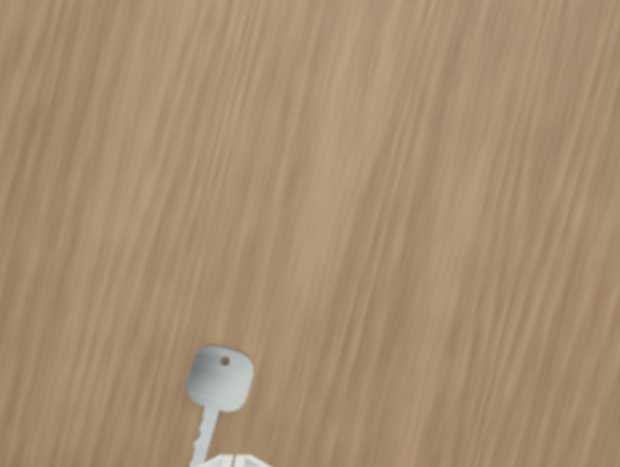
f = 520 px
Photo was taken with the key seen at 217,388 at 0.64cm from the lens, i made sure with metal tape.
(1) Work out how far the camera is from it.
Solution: That 0.64cm doesn't fit this picture. I'd estimate 21.5cm.
